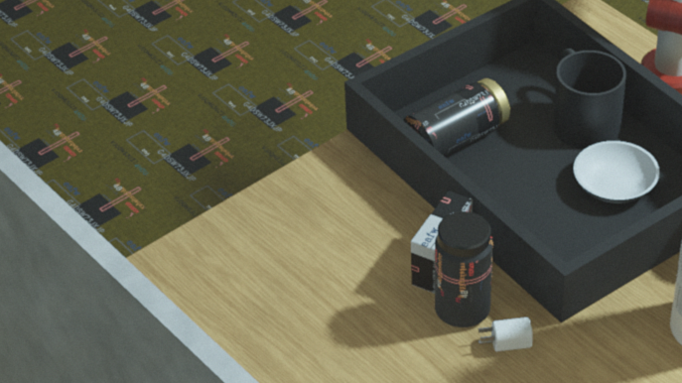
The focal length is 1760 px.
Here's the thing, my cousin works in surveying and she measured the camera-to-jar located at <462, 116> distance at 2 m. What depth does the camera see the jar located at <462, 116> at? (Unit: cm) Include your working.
Depth ≈ 200.0 cm (given)
So the depth is 200.0 cm.
